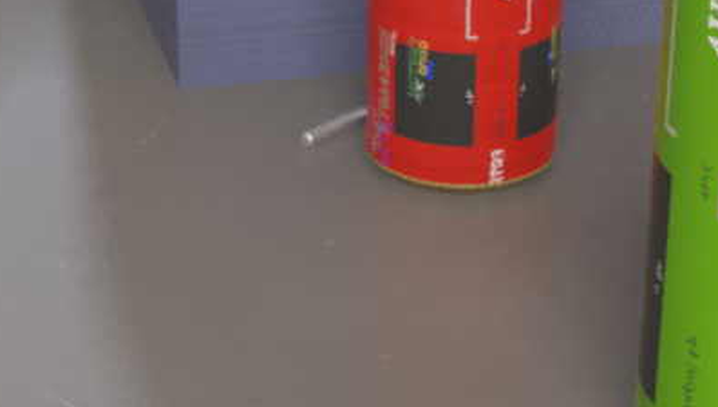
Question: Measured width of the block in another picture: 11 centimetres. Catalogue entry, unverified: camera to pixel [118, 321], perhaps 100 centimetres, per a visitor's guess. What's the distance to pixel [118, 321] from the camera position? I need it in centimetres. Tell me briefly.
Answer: Its depth is about 53.8 cm.

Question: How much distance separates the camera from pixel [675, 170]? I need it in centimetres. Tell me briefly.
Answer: Approximately 43.9 cm.

